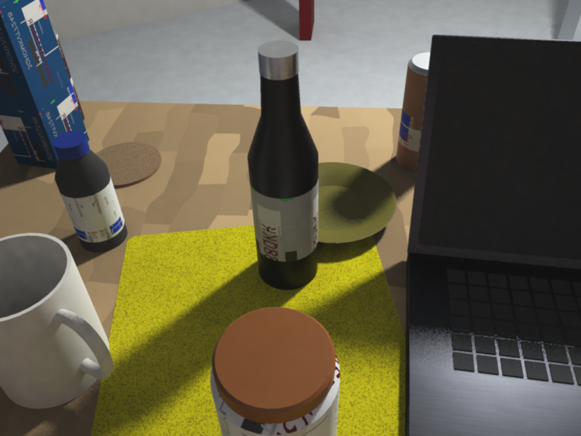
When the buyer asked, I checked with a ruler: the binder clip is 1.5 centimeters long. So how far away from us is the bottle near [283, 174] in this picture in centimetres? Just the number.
42.1

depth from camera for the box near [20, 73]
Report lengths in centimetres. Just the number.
58.8

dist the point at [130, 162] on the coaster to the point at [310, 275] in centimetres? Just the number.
30.4

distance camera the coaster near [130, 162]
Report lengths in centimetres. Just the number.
67.5

